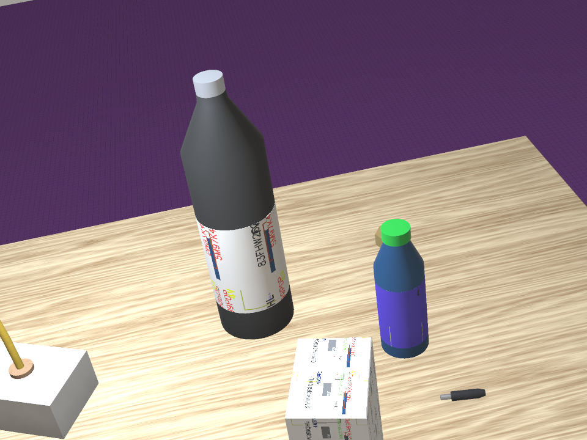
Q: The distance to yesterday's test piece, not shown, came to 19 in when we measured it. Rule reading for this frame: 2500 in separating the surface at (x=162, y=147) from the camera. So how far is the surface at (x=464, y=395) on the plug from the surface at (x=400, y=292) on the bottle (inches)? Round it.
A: 5 in
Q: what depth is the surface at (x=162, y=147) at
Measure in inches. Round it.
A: I think there's been a mix-up: it looks like 132 in, not 2500 in.
